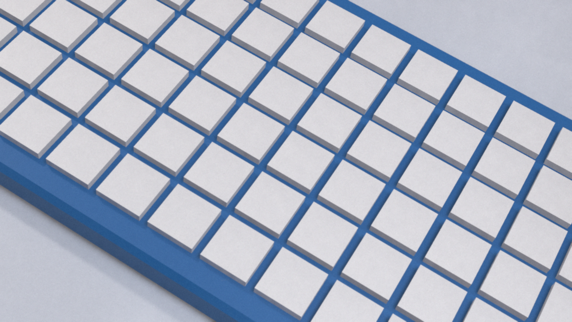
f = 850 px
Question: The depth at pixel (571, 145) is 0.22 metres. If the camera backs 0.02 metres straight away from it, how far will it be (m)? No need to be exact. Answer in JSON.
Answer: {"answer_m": 0.24}

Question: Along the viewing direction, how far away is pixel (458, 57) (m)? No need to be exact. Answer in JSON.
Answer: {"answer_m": 0.25}

